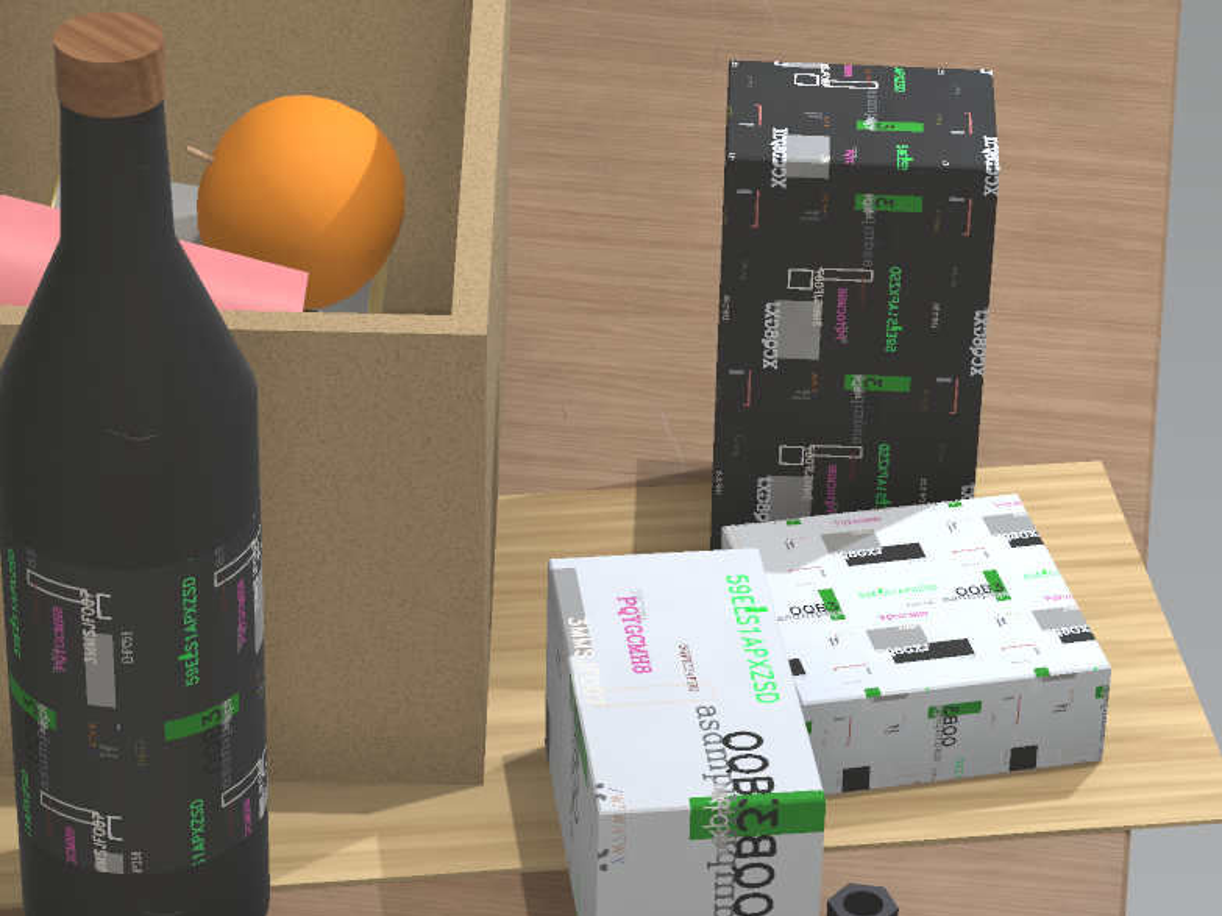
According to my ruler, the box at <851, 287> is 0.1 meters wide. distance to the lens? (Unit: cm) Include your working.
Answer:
True size ≈ 10.0 cm (your figure)
Opposite edges: (720, 304), (987, 315)
Size in pixels = √((987 − 720)² + (315 − 304)²) = 267 px
Focal length ≈ 4610 px
Distance = focal length × true size / size in pixels = 4610 × 10.0 / 267 = 172.7 cm
